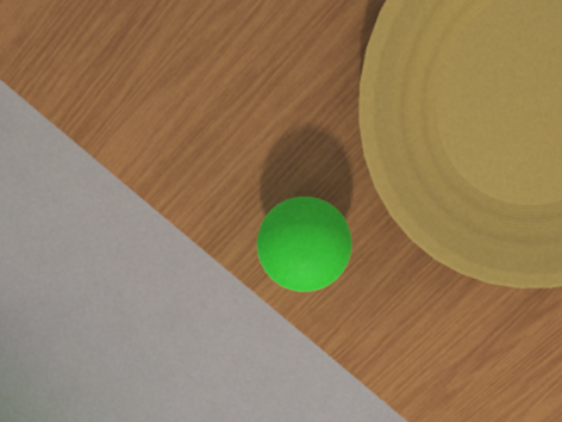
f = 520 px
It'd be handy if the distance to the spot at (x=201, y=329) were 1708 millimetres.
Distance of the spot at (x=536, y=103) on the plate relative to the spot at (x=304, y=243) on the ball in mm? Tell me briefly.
Approximately 166 millimetres.
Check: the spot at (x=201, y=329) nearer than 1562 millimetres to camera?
yep
